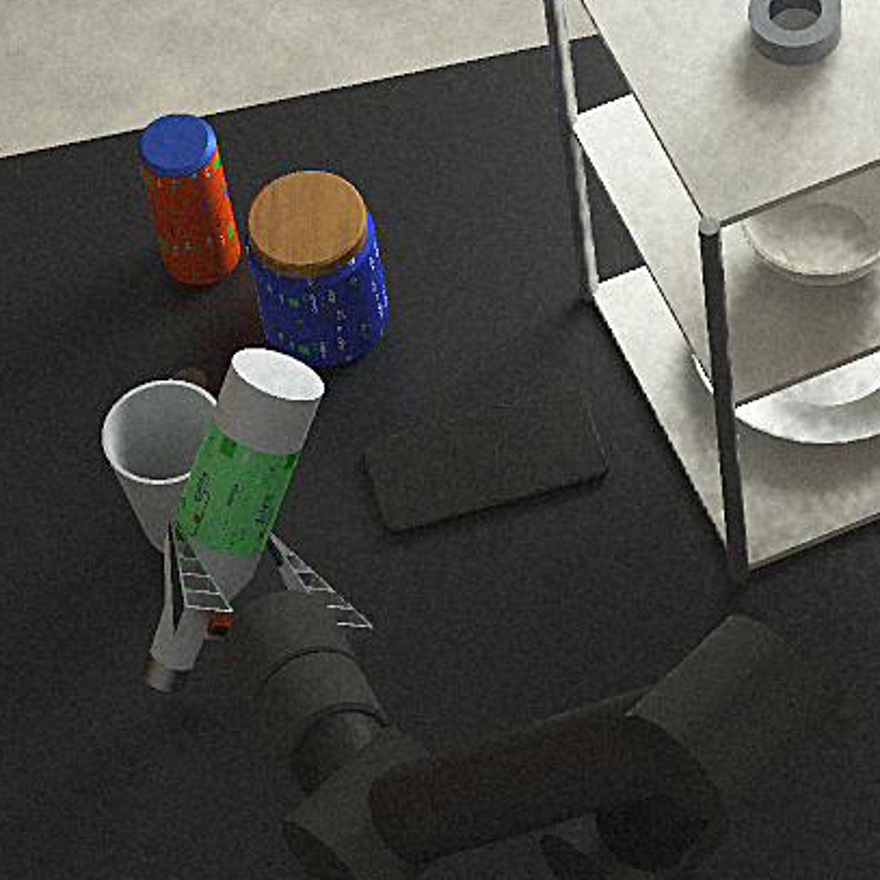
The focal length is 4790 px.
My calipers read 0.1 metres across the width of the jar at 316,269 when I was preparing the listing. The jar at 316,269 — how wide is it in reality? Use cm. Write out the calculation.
Physical span ~ 10.0 cm (as stated)
Answer: 10.0 cm
